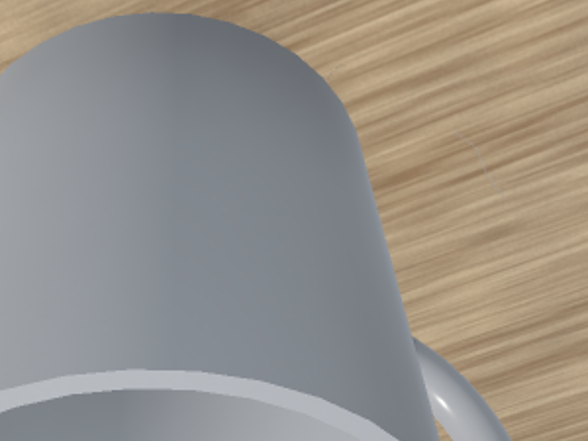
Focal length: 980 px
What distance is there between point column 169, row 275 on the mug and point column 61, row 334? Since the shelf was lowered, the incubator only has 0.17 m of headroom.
Approximately 0.015 m

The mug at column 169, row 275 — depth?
Approximately 0.12 m

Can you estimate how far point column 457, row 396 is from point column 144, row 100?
Approximately 0.091 m

